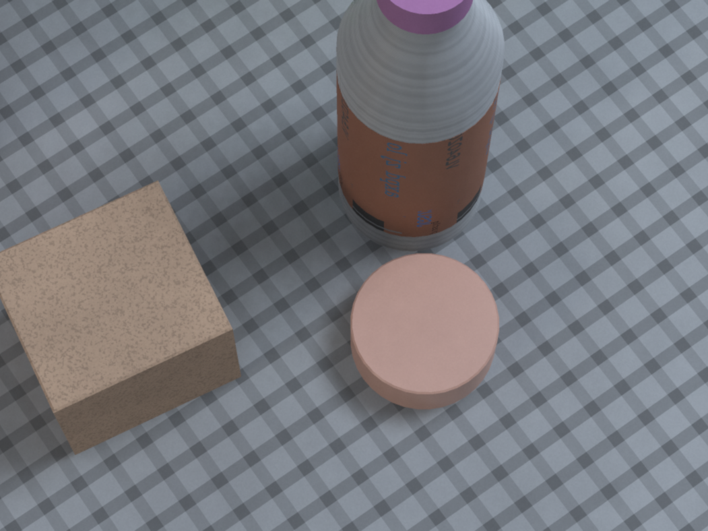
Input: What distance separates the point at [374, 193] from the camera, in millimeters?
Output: 686 mm
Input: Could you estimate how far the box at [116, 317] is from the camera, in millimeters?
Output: 660 mm
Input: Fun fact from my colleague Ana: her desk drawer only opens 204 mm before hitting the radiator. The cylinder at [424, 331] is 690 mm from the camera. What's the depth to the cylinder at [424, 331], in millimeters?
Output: 690 mm
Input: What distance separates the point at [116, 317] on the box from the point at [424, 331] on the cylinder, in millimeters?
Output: 110 mm
